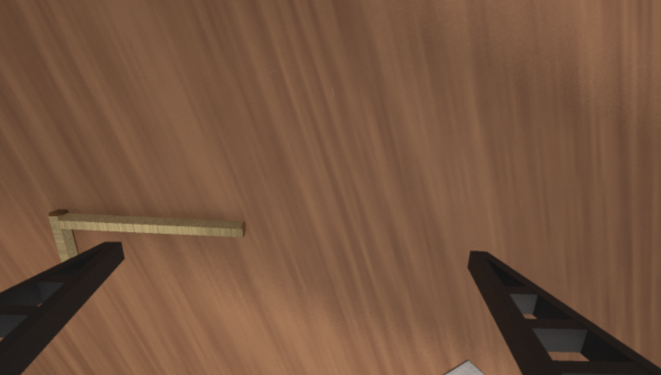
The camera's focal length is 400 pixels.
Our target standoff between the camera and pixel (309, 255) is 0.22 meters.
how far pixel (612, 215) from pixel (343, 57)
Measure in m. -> Somewhere around 0.125 meters.
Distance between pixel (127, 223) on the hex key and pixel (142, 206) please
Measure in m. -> The distance is about 0.009 meters.
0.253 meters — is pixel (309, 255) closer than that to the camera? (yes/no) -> yes
